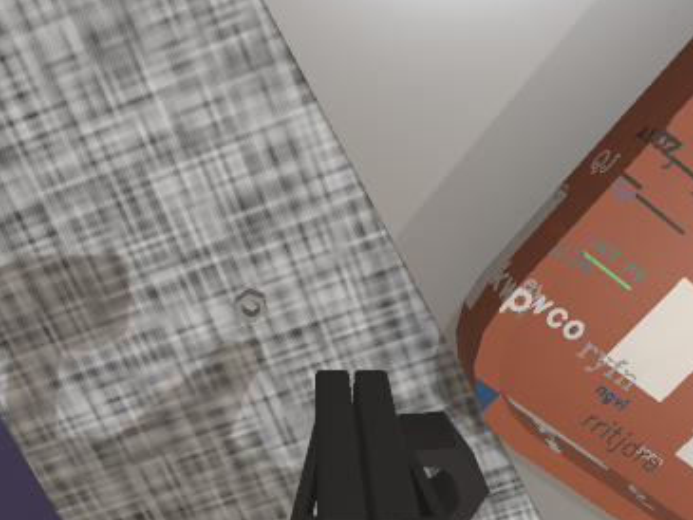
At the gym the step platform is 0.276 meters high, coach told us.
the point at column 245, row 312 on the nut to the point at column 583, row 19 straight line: 0.144 meters
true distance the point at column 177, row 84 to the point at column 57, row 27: 0.039 meters
